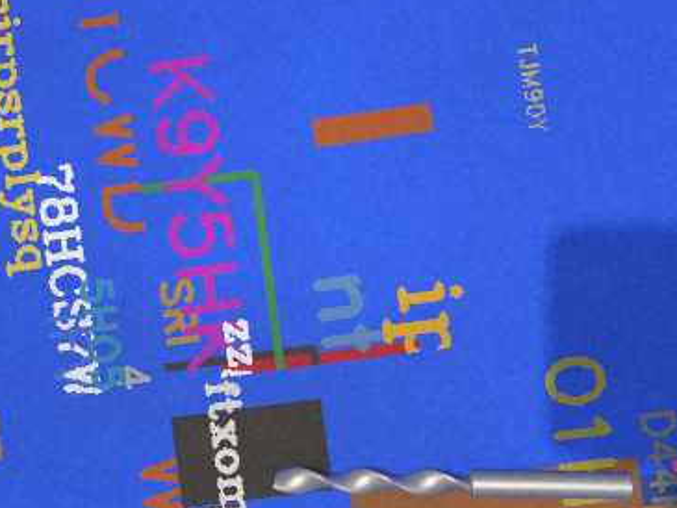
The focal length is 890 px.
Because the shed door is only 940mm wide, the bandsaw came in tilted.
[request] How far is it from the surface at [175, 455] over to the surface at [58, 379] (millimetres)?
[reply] Roughly 28mm in a straight line.
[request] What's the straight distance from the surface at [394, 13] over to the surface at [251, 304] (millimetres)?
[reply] Straight line: 63mm.
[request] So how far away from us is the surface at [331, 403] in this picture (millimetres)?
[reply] Its depth is about 172mm.
